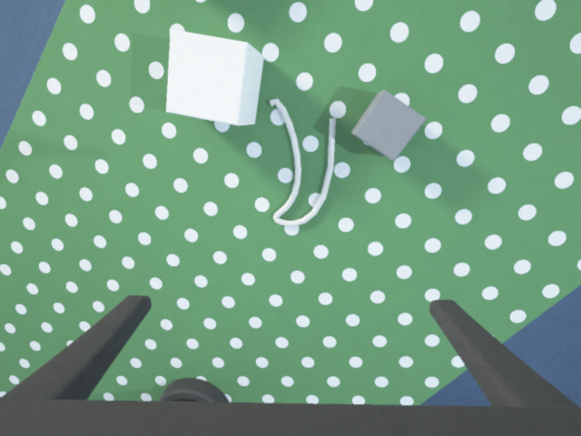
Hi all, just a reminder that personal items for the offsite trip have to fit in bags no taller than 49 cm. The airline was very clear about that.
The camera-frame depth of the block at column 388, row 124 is 24.7 cm.
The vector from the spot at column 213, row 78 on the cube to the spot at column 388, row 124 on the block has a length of 13.3 cm.
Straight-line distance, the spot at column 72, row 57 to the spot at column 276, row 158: 20.9 cm.
